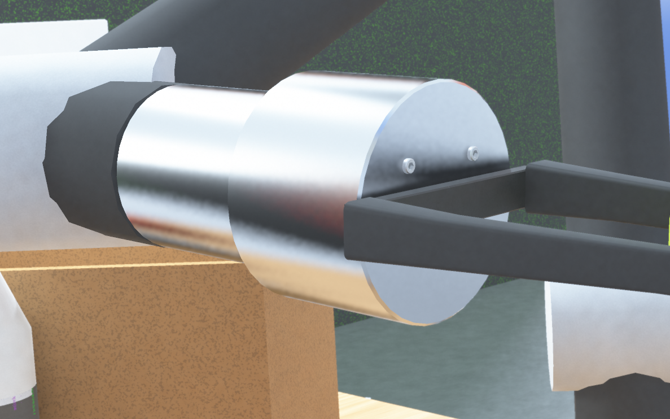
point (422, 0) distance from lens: 5281 mm.
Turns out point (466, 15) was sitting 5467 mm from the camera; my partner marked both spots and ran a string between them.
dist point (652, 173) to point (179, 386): 336 mm.
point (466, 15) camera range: 5467 mm.
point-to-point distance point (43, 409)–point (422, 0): 4507 mm.
